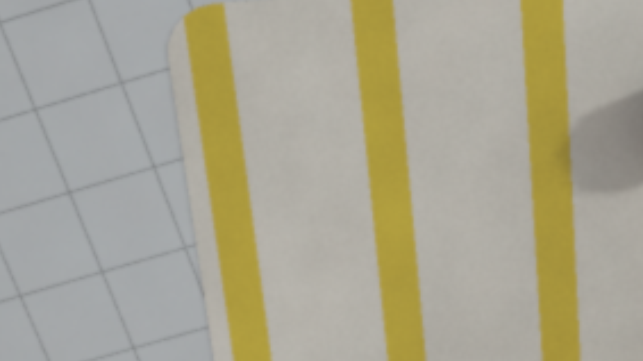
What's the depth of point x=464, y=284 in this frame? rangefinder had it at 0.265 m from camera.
0.265 m
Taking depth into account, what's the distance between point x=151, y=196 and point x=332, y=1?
0.052 m
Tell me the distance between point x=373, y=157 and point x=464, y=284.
0.032 m
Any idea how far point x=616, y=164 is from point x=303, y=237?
0.061 m
